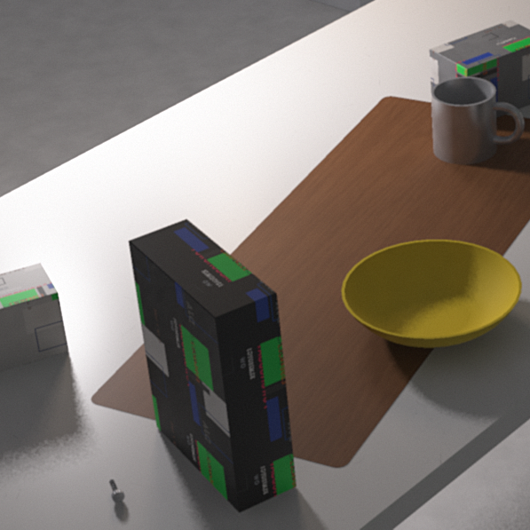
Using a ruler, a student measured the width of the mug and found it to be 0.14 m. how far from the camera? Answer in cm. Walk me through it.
Real size = 14.0 cm (your figure)
Opposite edges: (432, 120), (523, 120)
Size in pixels = 523 − 432 = 91 px
Focal length ≈ 1740 px
Depth = focal length × real size / size in pixels = 1740 × 14.0 / 91 = 267.7 cm
